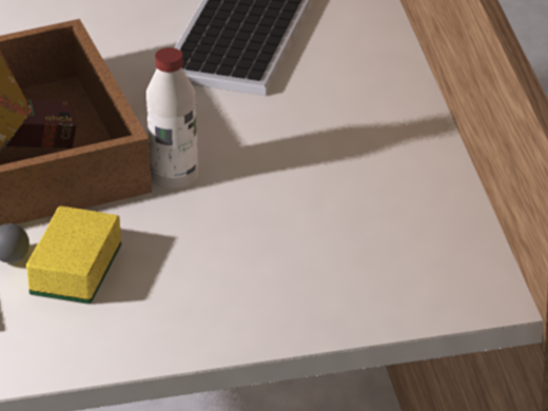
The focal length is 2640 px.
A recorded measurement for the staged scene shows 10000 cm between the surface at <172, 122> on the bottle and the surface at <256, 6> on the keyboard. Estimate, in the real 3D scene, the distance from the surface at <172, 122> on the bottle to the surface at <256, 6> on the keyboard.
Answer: 10000 cm can't be right. It looks like about 37 cm.
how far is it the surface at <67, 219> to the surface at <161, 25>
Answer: 45 cm
